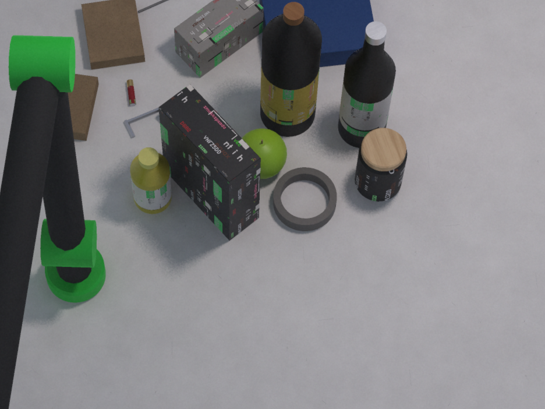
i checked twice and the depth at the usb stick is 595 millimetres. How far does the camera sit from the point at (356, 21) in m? Close to 2.72 m.
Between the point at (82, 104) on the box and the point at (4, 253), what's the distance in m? My estimate is 0.66 m.
